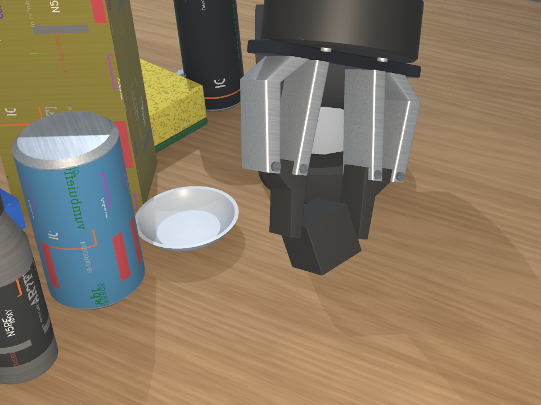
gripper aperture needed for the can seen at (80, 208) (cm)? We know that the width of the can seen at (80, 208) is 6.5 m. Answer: About 6.5 centimeters, going by the photo. Is 6.5 m a typo?
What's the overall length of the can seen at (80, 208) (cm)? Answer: Maybe 13.3 centimeters.
